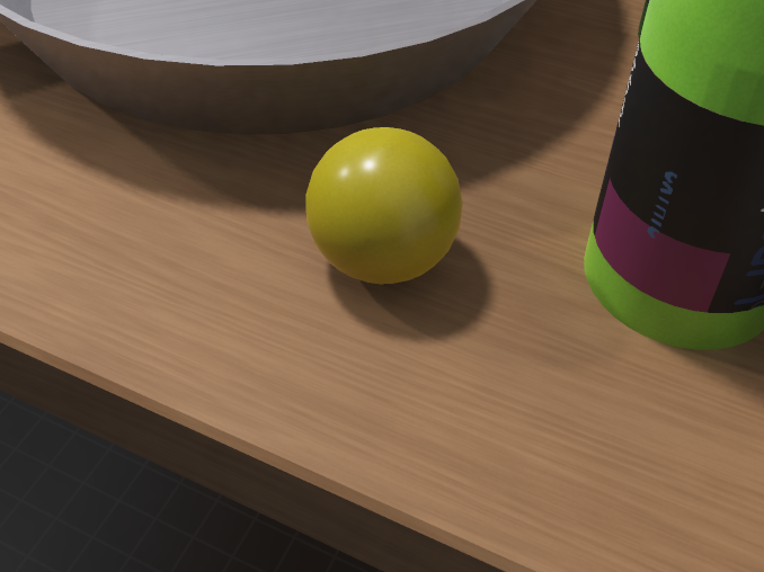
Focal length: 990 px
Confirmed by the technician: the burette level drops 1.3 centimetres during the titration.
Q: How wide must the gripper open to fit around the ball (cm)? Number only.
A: 4.1
